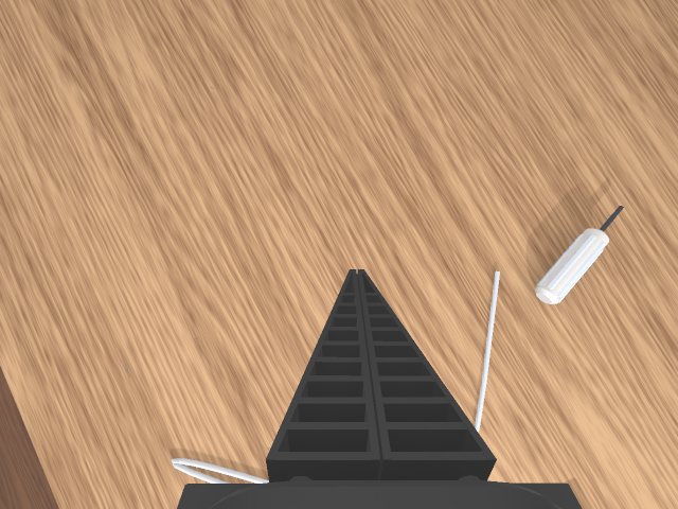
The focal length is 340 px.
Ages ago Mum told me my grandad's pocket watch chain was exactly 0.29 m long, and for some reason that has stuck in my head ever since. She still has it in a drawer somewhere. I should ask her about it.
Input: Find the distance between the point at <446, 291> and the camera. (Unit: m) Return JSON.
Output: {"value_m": 0.273}
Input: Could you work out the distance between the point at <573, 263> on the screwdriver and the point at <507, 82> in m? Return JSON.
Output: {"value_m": 0.17}
